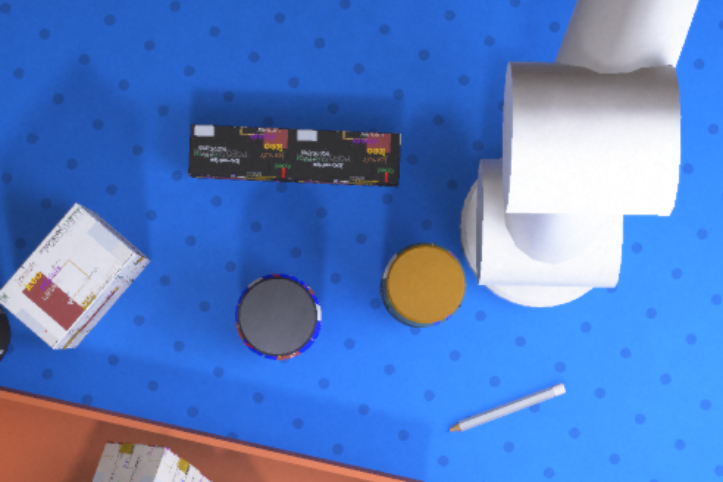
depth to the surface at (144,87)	2.08 m
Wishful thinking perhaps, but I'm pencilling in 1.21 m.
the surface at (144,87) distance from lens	2.08 m
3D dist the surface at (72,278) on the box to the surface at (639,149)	0.53 m
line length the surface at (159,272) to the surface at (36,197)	0.13 m
